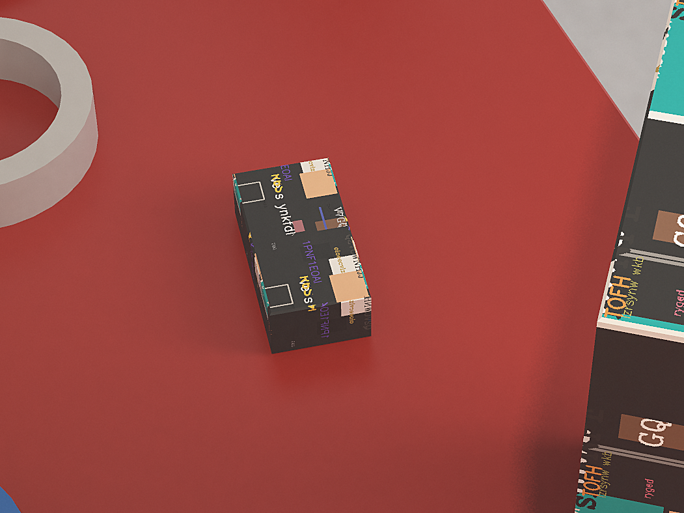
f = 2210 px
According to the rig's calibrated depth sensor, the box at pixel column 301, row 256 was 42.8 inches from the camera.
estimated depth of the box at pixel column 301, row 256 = 42.8 inches
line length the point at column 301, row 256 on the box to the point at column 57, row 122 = 6.3 inches
